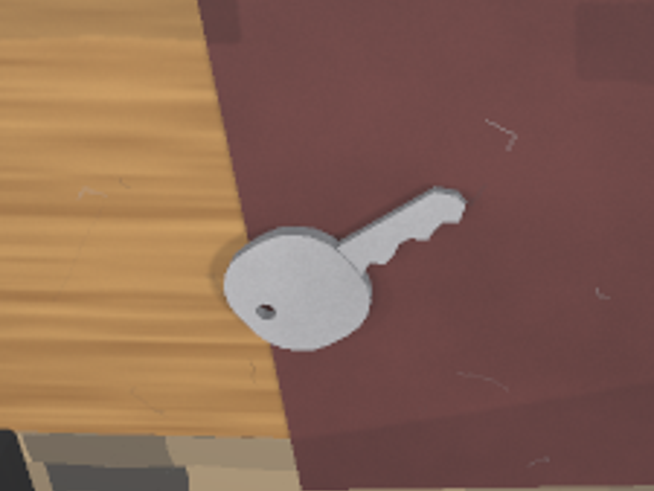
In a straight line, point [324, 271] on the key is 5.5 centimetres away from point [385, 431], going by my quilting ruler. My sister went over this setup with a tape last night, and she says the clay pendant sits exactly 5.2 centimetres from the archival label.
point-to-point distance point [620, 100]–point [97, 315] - 13.9 centimetres
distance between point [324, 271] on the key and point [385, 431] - 5.5 centimetres
